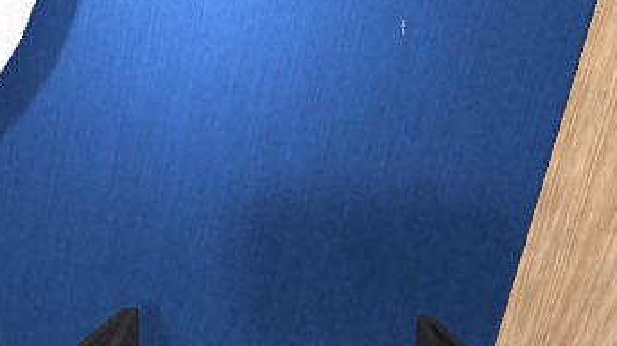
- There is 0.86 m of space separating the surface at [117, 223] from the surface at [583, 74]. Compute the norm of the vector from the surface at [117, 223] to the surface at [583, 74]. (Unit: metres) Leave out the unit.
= 0.86
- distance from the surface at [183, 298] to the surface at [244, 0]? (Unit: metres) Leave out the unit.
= 0.07
